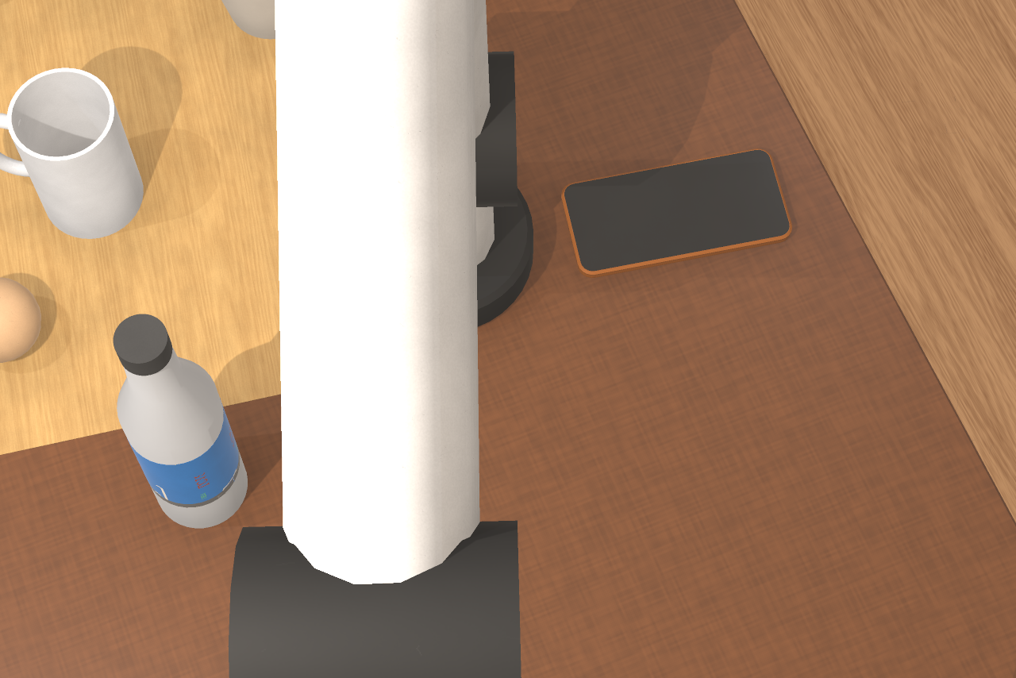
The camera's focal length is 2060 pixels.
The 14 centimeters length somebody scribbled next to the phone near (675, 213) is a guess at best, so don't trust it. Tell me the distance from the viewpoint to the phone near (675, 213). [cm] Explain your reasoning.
Real size: about 15.0 cm
Opposite edges: (569, 232), (782, 192)
Apparent size = sqrt((782 - 569)^2 + (232 - 192)^2) = 217 px
Depth = focal length * real size / apparent size = 2060 * 15.0 / 217 = 142.4 cm
